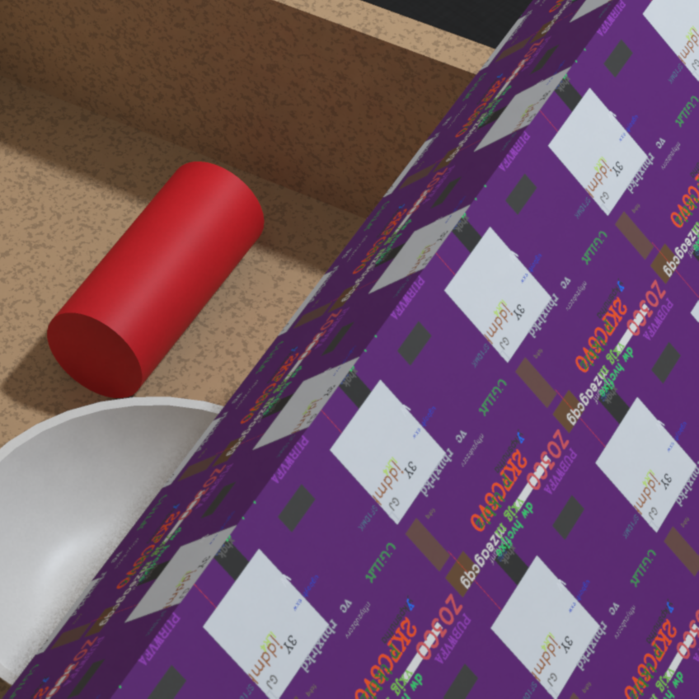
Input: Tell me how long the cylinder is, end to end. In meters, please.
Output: About 0.076 meters.
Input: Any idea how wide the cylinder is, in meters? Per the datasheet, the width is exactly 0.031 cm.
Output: That 0.031 cm doesn't fit this picture. I'd estimate 0.031 meters.
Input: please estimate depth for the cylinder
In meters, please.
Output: About 0.82 meters.
